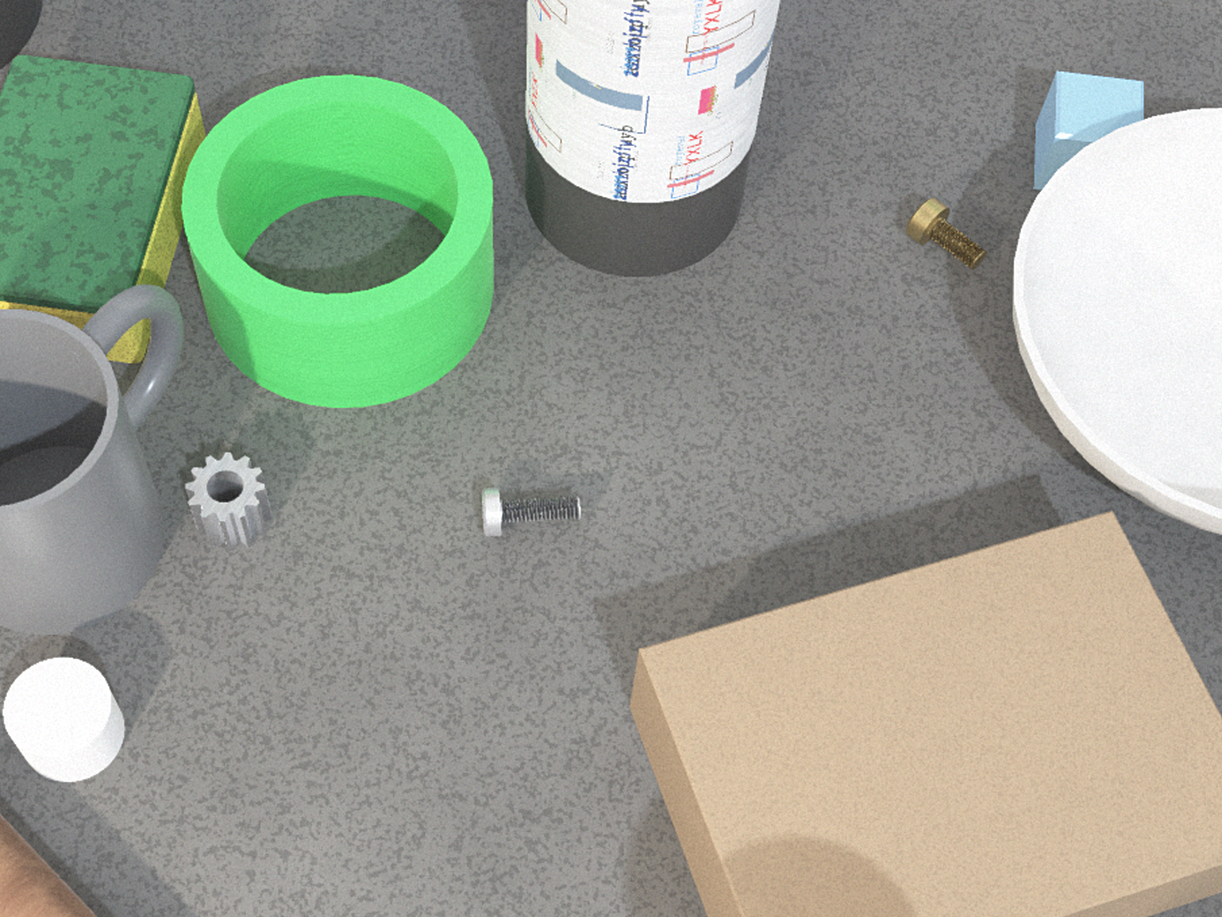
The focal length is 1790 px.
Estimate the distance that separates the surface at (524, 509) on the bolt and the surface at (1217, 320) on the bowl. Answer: around 243 mm
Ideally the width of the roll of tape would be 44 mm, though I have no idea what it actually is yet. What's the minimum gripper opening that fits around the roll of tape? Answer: around 94 mm
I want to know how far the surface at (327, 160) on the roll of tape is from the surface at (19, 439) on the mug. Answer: around 141 mm
